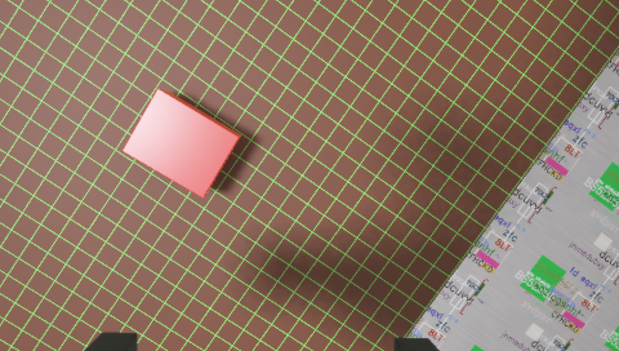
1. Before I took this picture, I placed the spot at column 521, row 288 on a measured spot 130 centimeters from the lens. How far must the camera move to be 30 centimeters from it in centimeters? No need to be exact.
100
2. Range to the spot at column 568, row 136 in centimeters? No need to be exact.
127
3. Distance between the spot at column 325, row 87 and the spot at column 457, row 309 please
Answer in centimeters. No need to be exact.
106
